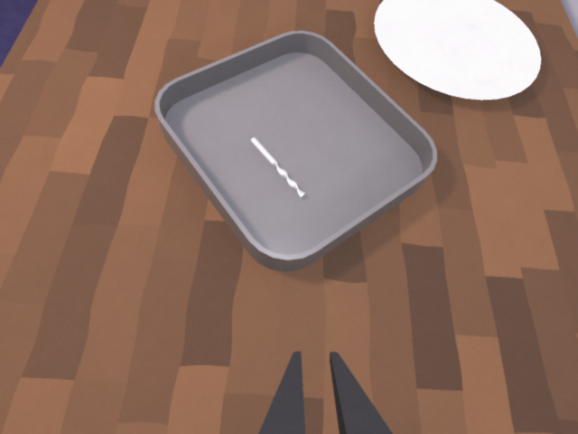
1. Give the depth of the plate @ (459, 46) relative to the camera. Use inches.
20.2
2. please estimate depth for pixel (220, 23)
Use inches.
19.5
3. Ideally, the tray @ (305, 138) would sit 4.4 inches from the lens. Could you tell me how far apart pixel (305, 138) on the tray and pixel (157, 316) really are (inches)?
9.1
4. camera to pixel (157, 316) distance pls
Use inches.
12.7
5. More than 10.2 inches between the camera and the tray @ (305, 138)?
yes
